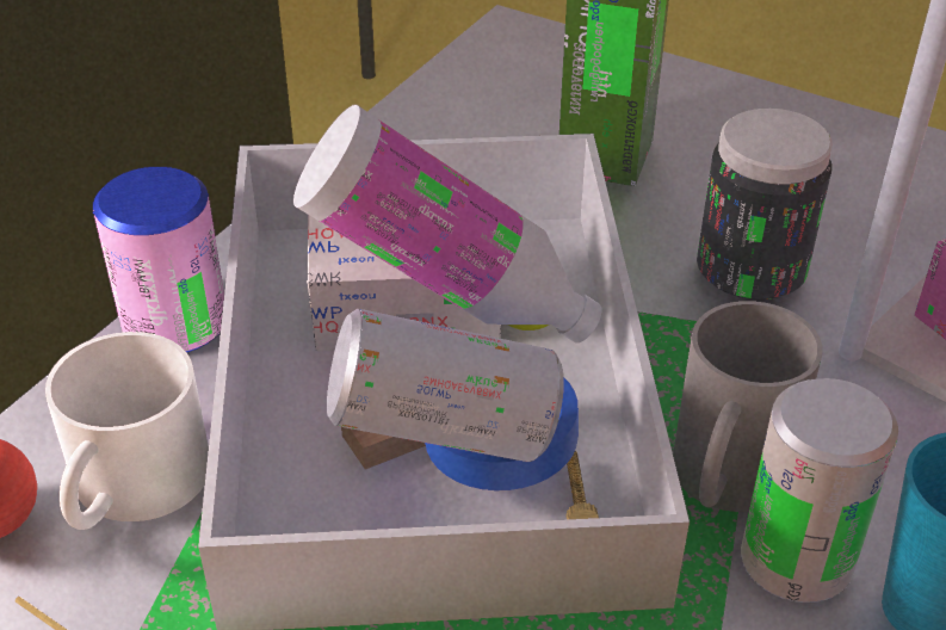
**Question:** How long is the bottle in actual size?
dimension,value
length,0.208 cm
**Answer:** About 0.208 m, going by the photo. Is 0.208 cm a typo?

